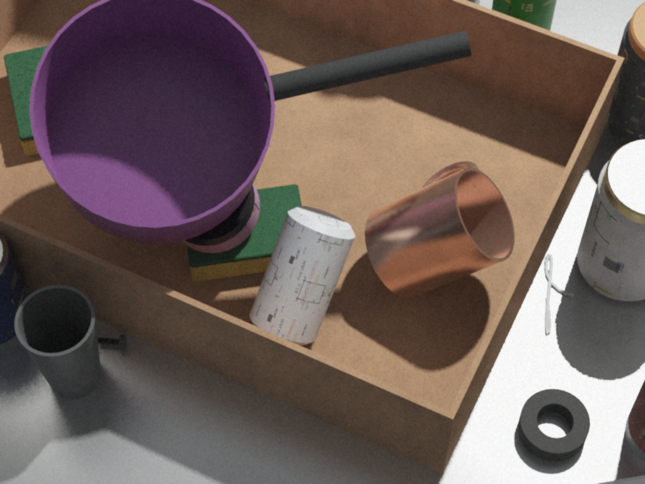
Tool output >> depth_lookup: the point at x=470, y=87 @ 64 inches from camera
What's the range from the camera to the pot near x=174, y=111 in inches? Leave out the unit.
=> 56.8
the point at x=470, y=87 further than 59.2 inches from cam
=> Yes
